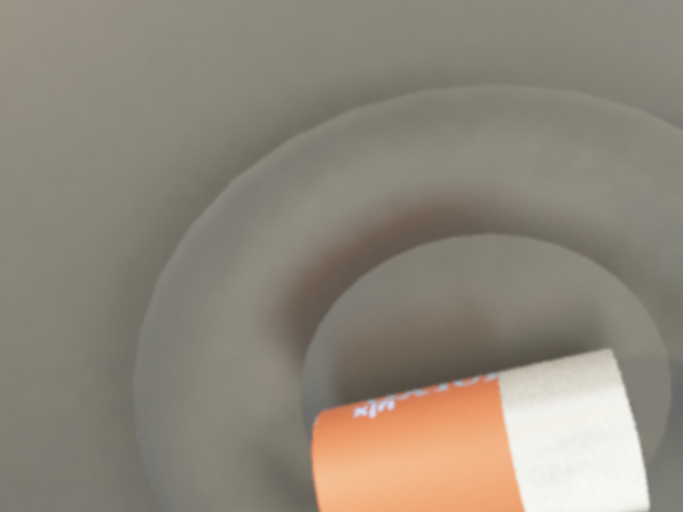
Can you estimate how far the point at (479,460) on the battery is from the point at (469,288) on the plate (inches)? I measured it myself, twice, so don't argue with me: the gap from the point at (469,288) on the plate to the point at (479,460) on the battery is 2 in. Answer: 2 in
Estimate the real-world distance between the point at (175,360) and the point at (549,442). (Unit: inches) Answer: 4.1 in
